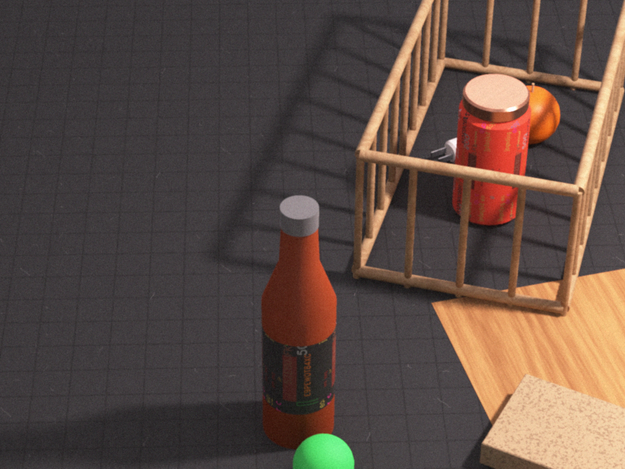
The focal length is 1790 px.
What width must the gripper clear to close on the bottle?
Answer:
Just about 0.06 metres.
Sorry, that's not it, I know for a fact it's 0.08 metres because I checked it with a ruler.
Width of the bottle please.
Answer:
Based on your figure, 0.08 metres.
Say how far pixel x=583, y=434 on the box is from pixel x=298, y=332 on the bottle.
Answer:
I get 0.35 metres.
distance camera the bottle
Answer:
That's 1.9 metres.
